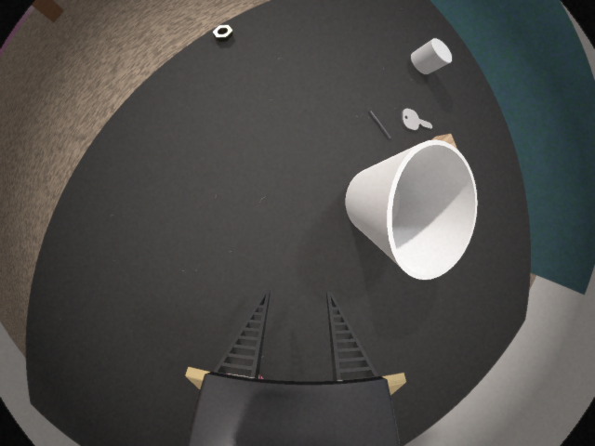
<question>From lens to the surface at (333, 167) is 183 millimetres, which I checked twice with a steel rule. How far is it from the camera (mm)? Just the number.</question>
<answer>183</answer>
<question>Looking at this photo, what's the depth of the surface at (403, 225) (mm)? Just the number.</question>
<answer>185</answer>
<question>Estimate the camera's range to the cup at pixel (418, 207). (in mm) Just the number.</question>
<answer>175</answer>
